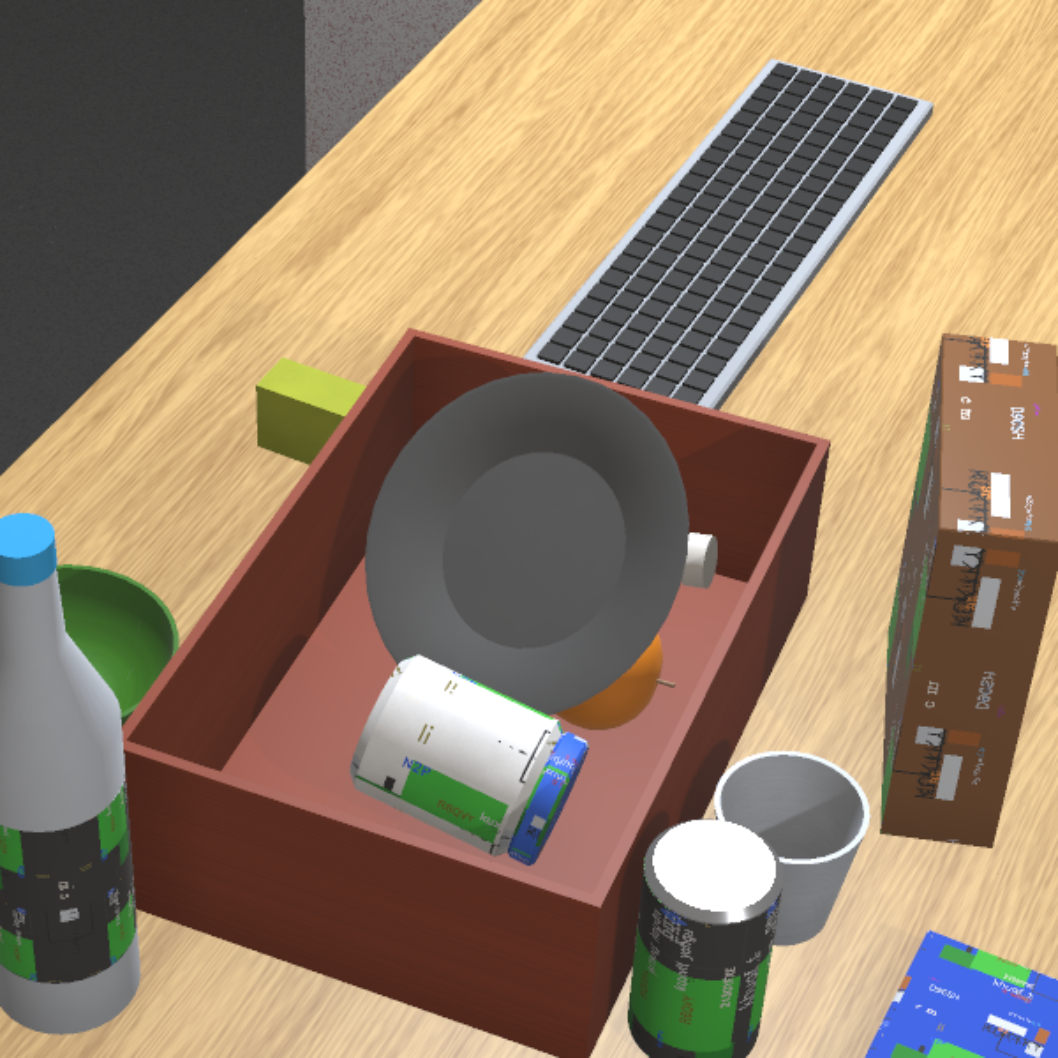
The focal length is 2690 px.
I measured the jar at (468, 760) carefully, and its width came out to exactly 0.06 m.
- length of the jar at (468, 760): 0.09 m
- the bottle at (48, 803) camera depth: 0.97 m
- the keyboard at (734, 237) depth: 1.45 m
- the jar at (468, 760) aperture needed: 0.06 m
